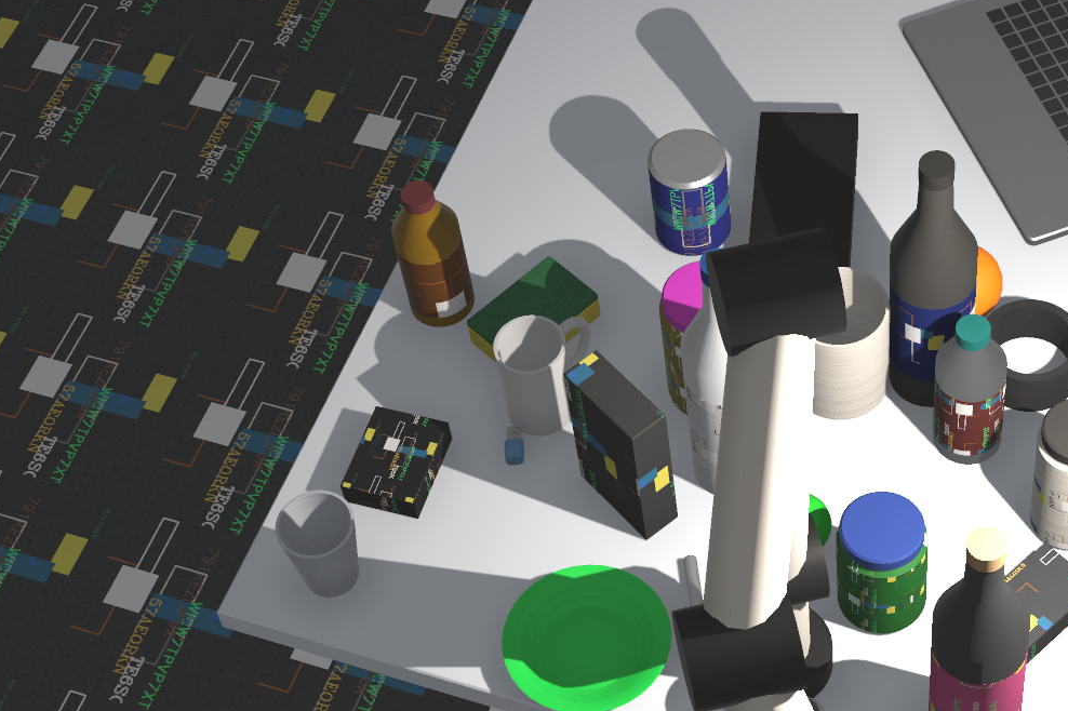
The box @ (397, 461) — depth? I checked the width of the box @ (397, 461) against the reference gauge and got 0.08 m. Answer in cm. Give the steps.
True size = 8.0 cm (your figure)
Edges: (358, 445), (435, 478)
Size in the image = √((435 - 358)² + (478 - 445)²) = 84 px
Focal length ≈ 2480 px
Distance from the camera = focal length · true size / size in the image = 2480 · 8.0 / 84 = 236.2 cm
